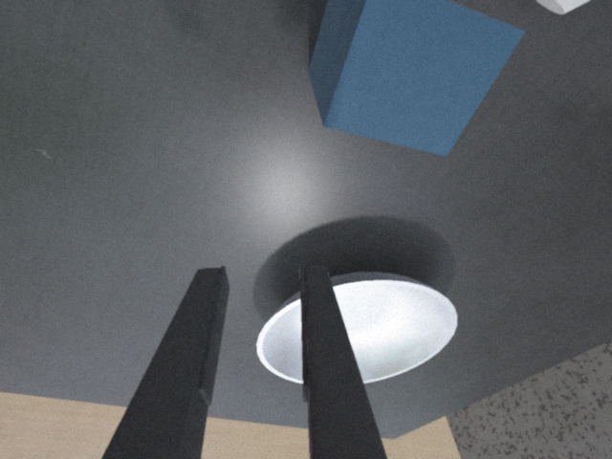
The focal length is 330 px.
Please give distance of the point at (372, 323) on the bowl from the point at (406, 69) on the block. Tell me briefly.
Around 19.5 centimeters, point to point.
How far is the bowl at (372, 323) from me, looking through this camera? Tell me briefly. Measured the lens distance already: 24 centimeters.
24 centimeters.
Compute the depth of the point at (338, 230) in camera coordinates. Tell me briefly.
18 centimeters from the camera.
